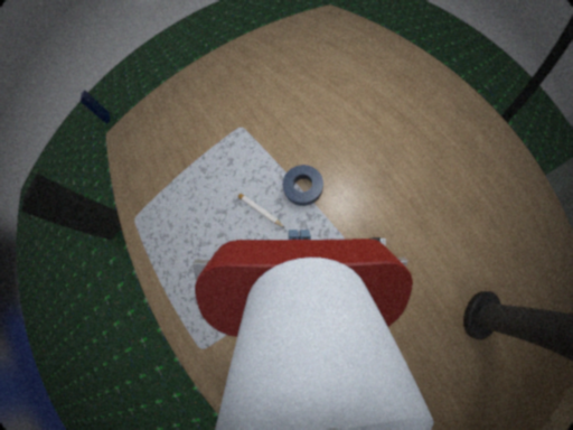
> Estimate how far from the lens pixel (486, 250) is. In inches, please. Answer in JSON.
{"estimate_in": 11.5}
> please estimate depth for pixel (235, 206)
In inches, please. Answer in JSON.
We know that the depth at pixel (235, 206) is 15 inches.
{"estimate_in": 15}
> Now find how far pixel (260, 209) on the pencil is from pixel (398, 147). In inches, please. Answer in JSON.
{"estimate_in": 11.3}
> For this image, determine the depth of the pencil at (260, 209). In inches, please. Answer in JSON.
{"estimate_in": 14.3}
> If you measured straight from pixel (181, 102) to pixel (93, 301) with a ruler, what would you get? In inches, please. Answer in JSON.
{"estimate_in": 74.9}
